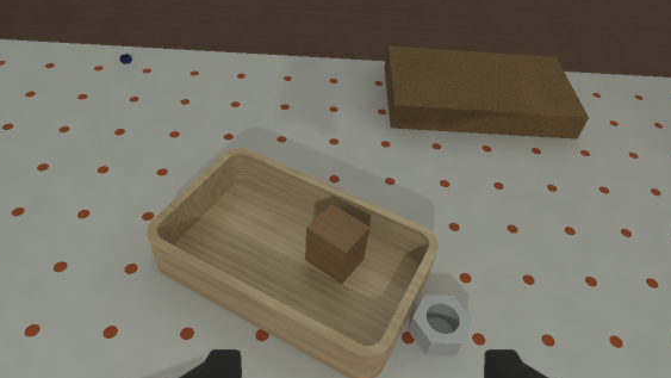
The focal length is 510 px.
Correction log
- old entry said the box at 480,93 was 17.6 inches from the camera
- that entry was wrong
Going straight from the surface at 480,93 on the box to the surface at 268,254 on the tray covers 9.6 inches.
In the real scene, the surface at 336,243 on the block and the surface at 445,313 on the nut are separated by 3.2 inches, point to point.
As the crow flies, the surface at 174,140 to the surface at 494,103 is 10.9 inches.
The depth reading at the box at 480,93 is 17.9 inches.
